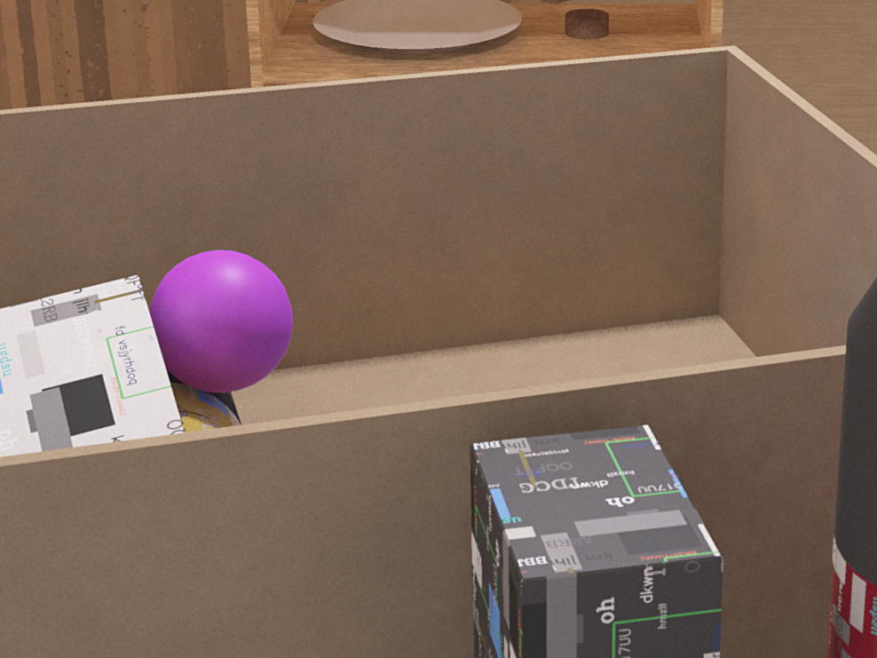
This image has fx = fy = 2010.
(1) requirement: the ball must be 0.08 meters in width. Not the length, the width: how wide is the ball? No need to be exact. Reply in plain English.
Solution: The ball measures 0.06 meters across.
